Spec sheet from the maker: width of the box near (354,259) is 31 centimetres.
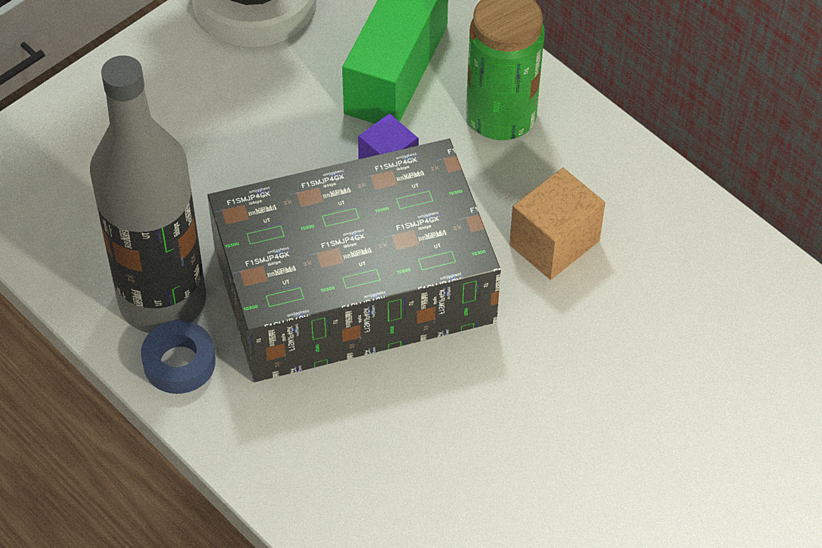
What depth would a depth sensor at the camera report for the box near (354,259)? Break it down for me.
True span ≈ 31.0 cm (as stated)
Endpoints: (226, 289), (484, 225)
Span in the image = √((484 − 226)² + (289 − 225)²) = 266 px
Focal length ≈ 1980 px
Distance = focal length × true span ÷ span in the image = 1980 × 31.0 ÷ 266 = 230.8 cm
